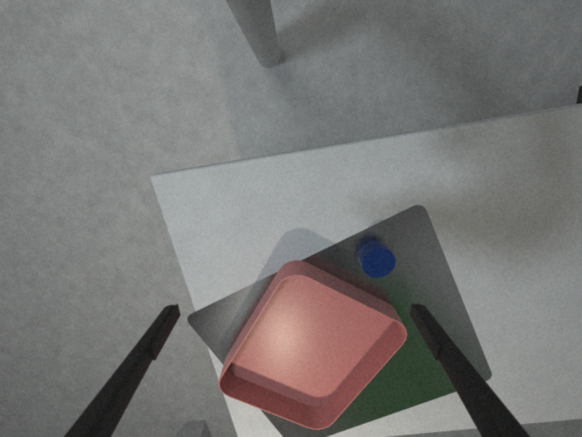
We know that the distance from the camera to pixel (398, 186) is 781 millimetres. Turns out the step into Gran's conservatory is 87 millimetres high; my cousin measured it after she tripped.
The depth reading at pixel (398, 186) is 781 millimetres.
